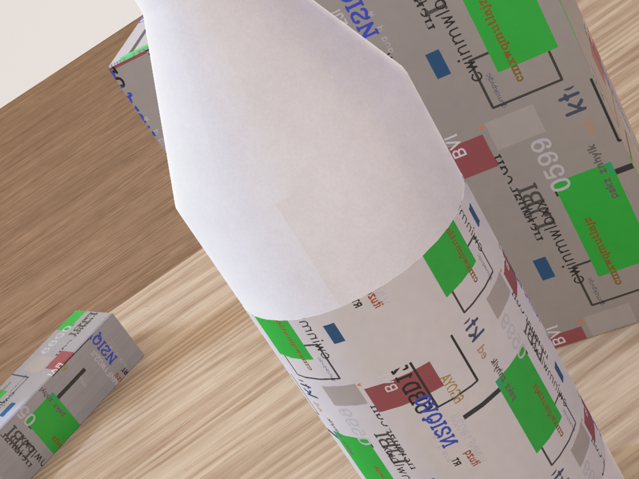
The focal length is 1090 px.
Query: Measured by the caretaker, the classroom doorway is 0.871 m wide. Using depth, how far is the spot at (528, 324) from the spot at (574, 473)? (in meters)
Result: approximately 0.051 m
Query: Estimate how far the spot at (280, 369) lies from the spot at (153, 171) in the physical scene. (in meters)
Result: approximately 2.406 m
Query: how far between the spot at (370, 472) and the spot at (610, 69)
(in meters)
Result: approximately 0.406 m
